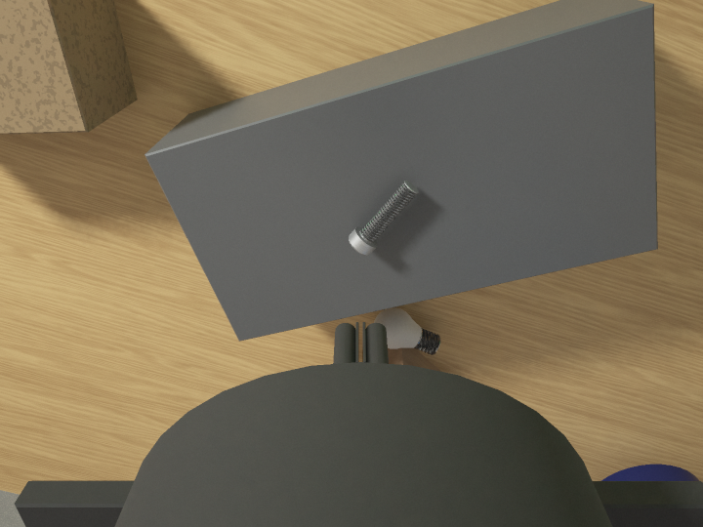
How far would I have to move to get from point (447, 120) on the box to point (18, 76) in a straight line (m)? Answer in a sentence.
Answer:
That's roughly 0.175m.
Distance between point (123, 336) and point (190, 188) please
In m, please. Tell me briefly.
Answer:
Close to 0.172m.
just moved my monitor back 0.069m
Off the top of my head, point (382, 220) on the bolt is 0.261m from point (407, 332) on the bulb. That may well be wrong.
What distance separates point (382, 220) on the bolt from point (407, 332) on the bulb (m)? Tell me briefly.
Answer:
Somewhere around 0.115m.
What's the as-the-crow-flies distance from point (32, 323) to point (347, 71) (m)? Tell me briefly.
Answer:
Roughly 0.269m in a straight line.
